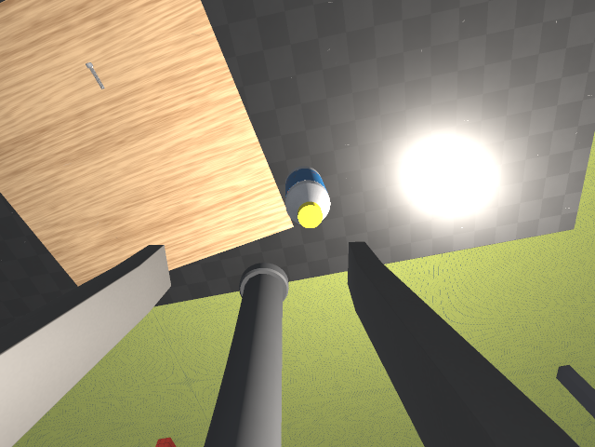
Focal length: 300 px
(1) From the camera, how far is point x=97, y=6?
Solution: The camera is 37.6 cm from point x=97, y=6.
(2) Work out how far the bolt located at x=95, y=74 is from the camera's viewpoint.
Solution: Roughly 40.2 cm from the viewpoint.
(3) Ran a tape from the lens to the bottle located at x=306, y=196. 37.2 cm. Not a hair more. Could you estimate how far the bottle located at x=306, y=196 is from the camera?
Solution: That's 37.2 cm.
